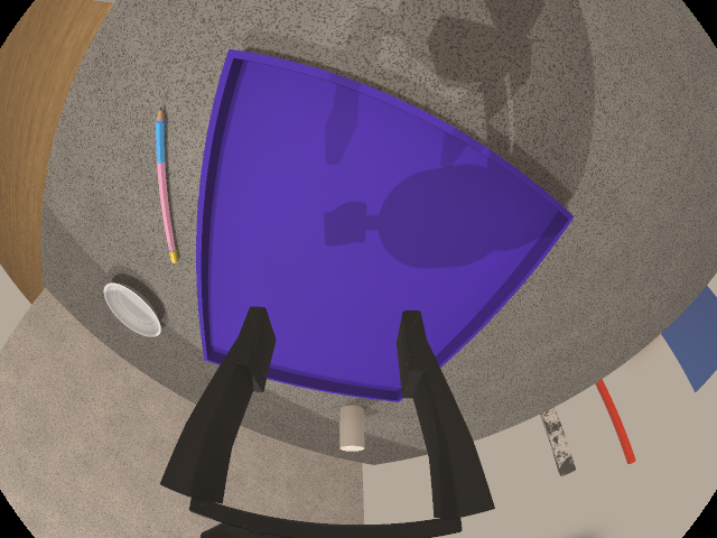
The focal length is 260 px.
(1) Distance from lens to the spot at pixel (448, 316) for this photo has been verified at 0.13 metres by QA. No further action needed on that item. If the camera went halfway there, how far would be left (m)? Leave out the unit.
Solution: 0.065
